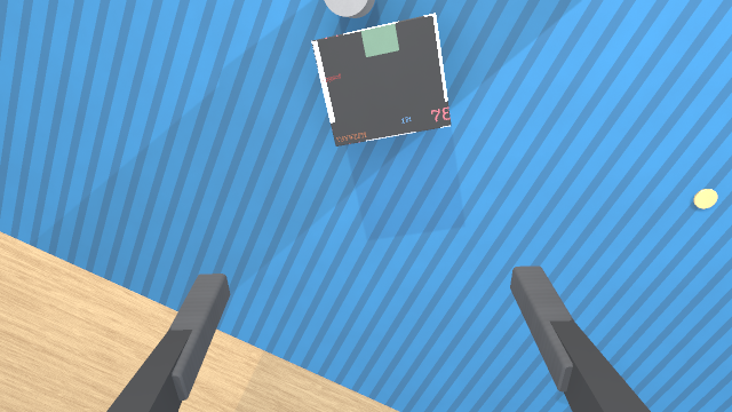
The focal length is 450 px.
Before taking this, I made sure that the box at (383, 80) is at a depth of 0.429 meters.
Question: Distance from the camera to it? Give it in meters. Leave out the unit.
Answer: 0.429

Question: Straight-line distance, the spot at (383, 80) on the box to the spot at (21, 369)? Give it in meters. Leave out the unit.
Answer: 2.575

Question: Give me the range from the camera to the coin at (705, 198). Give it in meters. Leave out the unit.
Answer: 0.501

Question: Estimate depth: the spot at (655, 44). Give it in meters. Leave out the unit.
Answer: 0.452

